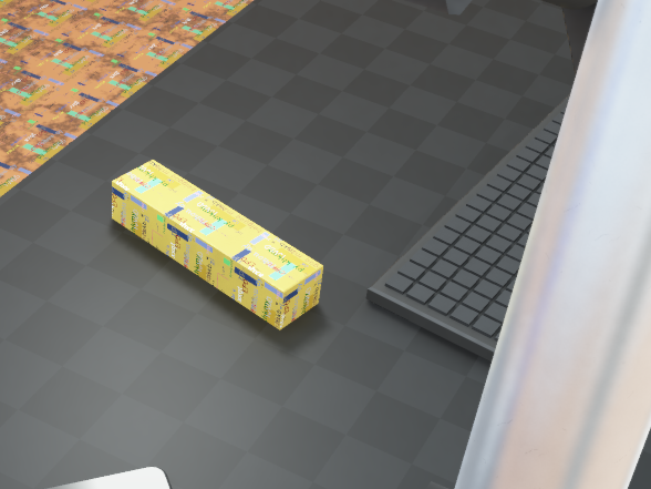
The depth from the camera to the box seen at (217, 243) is 95.7cm.
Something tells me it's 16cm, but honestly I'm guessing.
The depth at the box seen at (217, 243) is 95.7cm.
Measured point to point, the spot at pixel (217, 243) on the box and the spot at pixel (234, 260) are 2.2cm apart.
